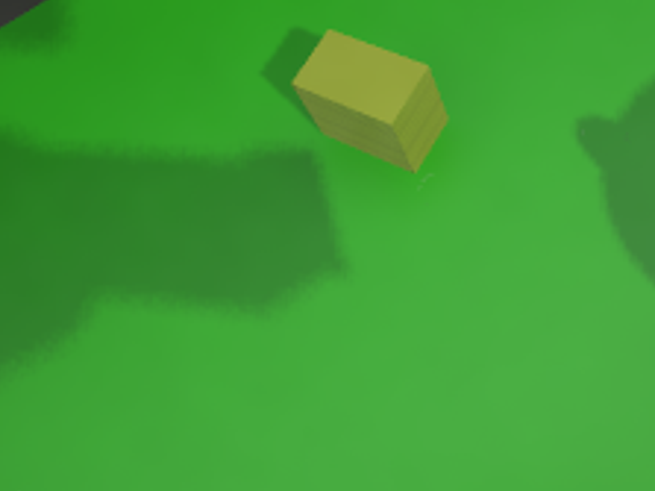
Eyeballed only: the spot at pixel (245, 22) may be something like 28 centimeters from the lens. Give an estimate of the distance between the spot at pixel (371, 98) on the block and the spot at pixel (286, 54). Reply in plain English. It comes to 7.2 centimeters.
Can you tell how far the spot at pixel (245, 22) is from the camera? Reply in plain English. Close to 34.2 centimeters.
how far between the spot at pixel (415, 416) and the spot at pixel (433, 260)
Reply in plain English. My estimate is 4.9 centimeters.
